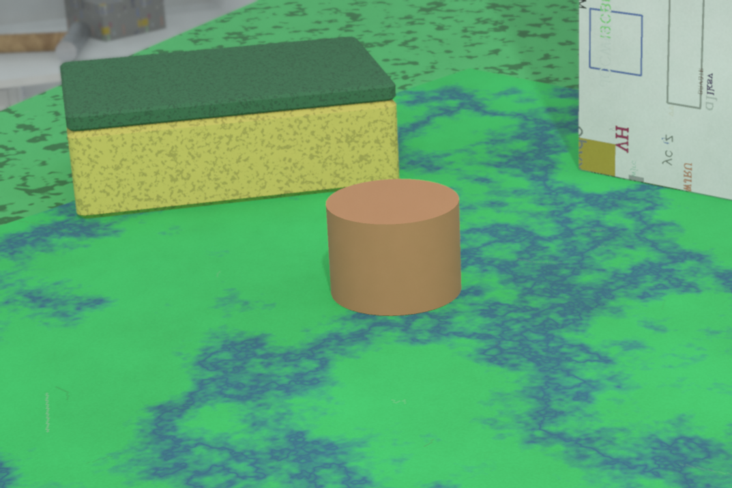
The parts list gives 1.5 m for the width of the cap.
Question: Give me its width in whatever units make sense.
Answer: 1.5 m can't be right. It looks like about 1.5 inches.

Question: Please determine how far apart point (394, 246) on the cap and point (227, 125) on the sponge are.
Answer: around 4.5 inches

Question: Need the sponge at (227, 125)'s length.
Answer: around 4.3 inches

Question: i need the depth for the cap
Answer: around 17.8 inches

